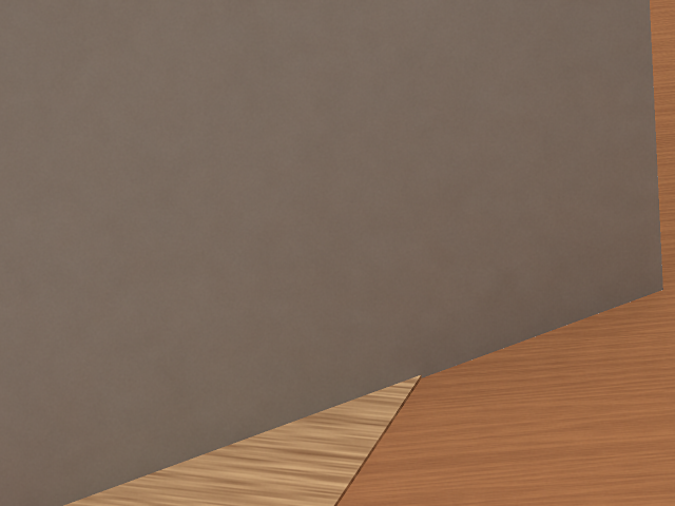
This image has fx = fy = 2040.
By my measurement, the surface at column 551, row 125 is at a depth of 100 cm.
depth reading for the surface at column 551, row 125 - 100 cm.
